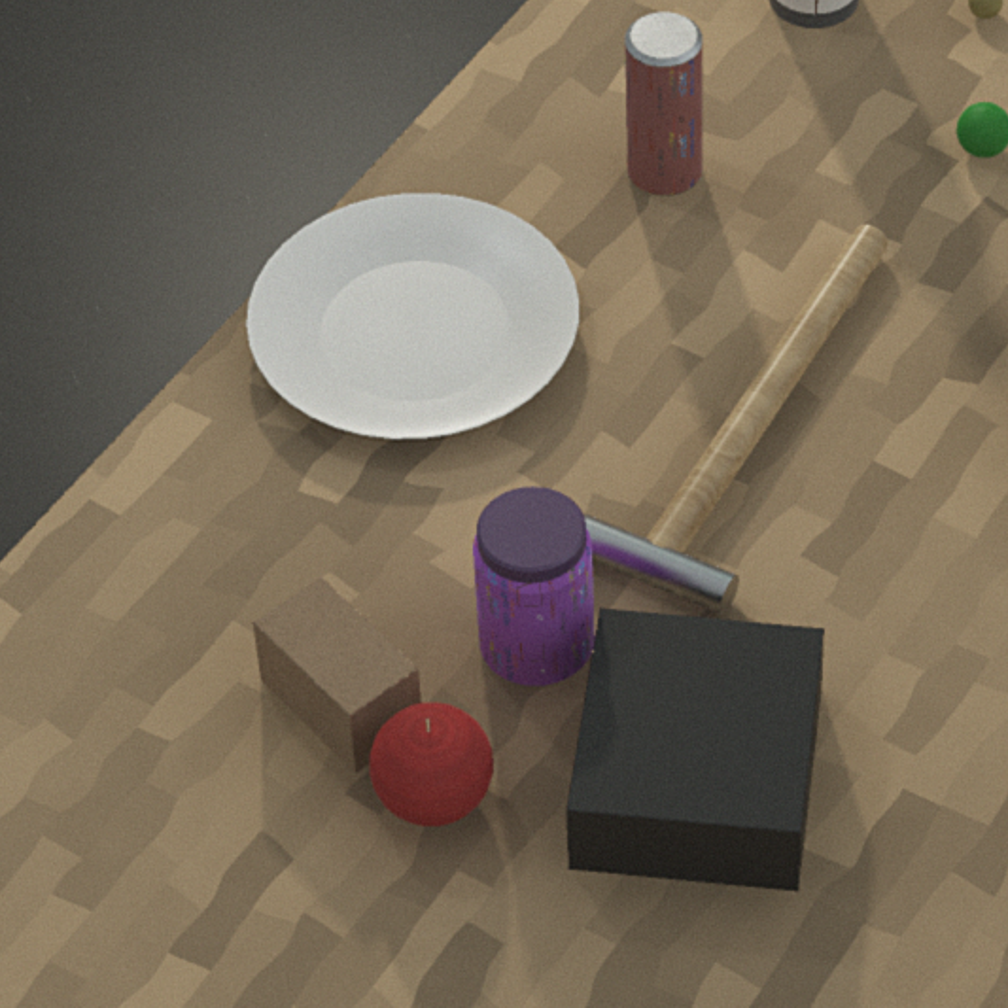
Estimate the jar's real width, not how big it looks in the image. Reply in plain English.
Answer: Looks like 0.07 metres.
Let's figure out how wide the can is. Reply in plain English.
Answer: roughly 0.05 metres
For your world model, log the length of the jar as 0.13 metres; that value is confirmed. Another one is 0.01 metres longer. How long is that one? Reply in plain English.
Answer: Going by the figure you gave, it's 0.14 metres.
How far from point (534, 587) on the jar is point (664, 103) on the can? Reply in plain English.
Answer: 0.43 metres
